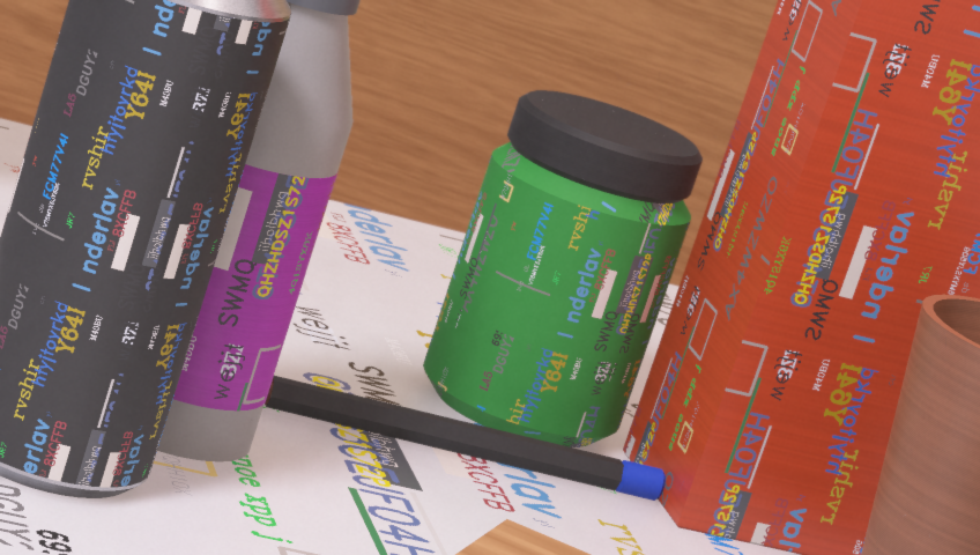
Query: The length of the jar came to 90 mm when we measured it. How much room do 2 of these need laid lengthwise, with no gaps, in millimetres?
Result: 180 mm
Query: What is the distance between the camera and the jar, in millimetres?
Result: 845 mm
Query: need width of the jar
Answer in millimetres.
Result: 53 mm
